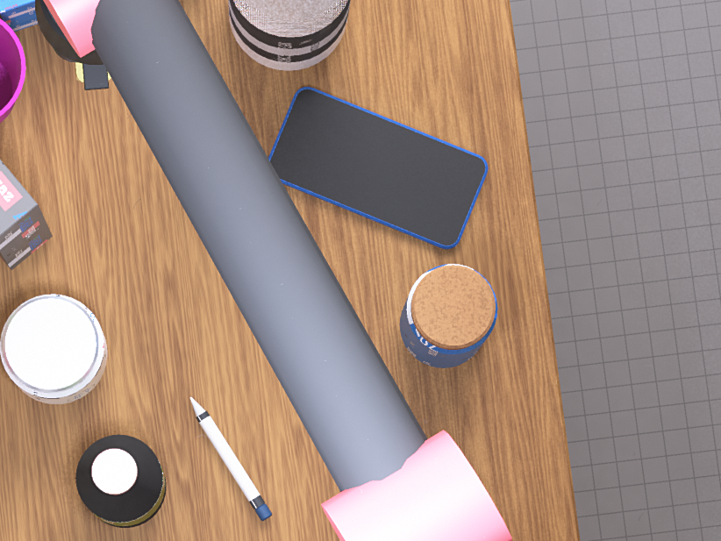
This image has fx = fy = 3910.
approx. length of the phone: 0.15 m
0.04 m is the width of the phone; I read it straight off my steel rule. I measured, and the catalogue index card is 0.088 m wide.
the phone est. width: 0.04 m
